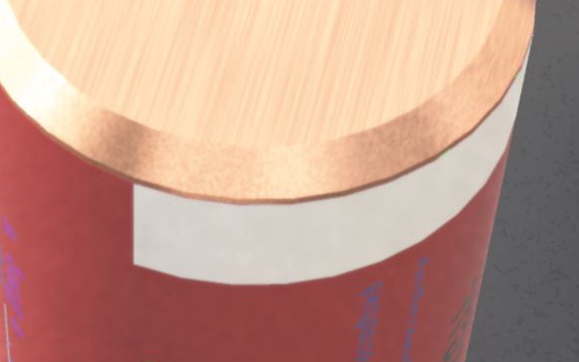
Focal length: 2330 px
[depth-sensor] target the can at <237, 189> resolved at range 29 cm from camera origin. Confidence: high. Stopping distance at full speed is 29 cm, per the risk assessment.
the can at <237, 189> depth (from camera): 29 cm
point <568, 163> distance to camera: 47.4 cm
